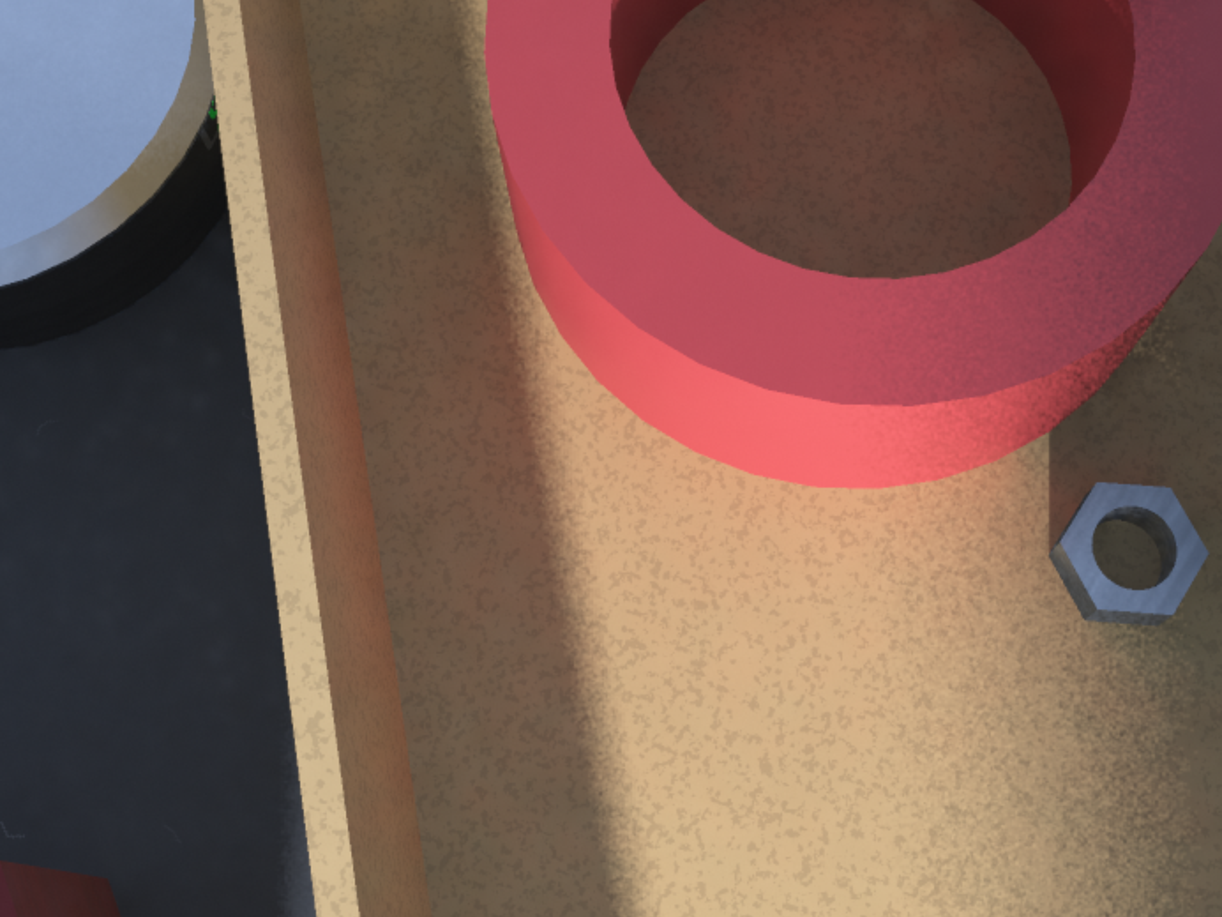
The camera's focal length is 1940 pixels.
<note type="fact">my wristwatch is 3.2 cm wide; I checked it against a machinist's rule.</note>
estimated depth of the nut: 29.6 cm.
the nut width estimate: 2 cm.
